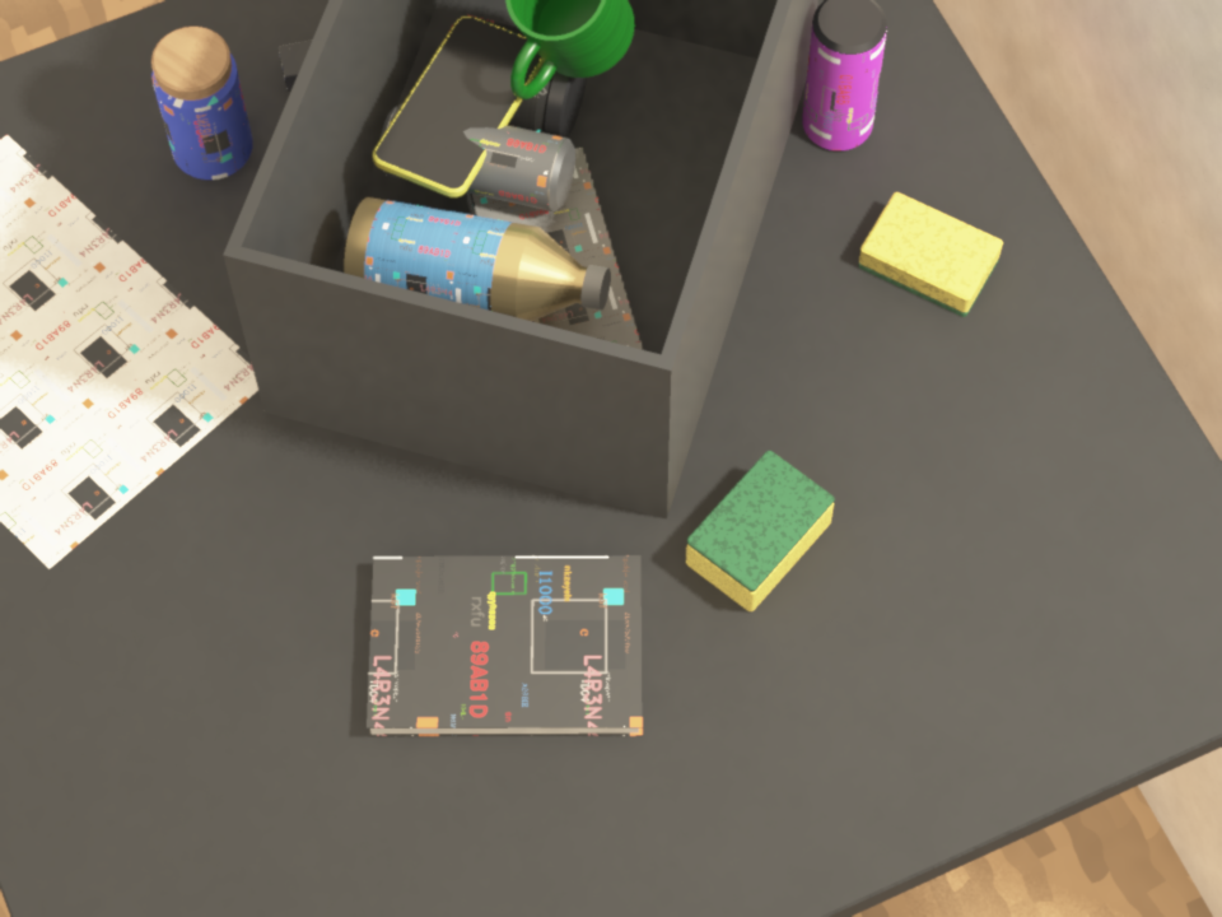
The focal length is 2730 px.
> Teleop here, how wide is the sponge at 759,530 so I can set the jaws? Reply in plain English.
0.06 m wide.
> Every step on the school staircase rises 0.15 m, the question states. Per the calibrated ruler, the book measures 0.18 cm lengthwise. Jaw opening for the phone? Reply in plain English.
Around 0.07 m across.
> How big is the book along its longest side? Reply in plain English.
0.18 cm can't be right. It looks like about 0.18 m.
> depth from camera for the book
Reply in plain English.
The depth is 1.85 m.
